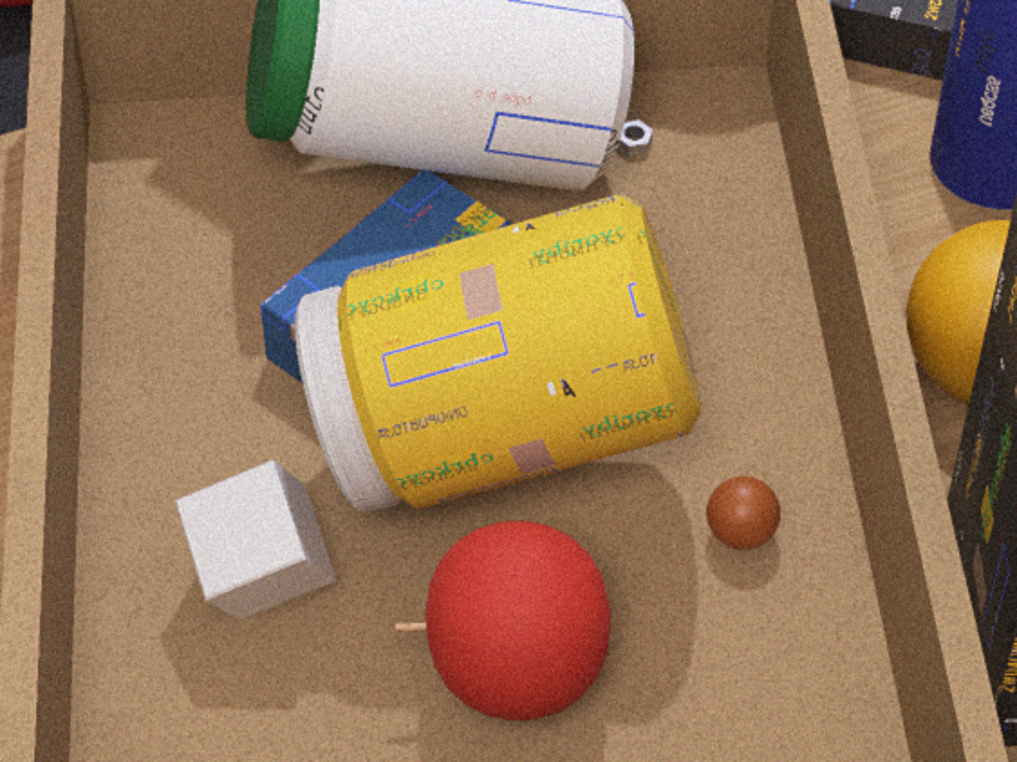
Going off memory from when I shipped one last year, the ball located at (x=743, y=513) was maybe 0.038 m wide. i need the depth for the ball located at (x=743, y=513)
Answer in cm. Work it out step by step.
Real size ~ 2.5 cm
Opposite edges: (707, 513), (779, 513)
Size in pixels = 779 - 707 = 72 px
Focal length ~ 2570 px
Depth = focal length * real size / size in pixels = 2570 * 2.5 / 72 = 89.2 cm
